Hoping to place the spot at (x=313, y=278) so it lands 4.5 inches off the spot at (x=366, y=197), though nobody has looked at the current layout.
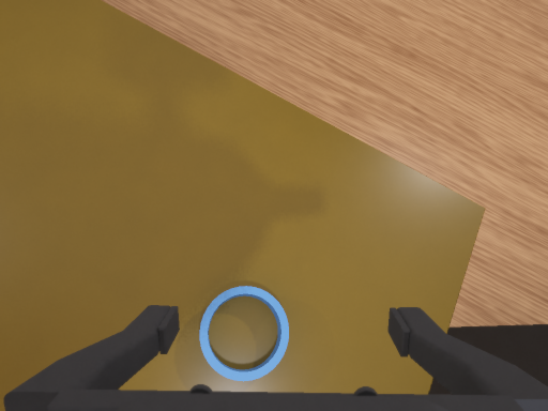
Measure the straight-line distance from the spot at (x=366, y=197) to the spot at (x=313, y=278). 5.2 inches
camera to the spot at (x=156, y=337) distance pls 4.3 inches
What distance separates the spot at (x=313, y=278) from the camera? 16.3 inches
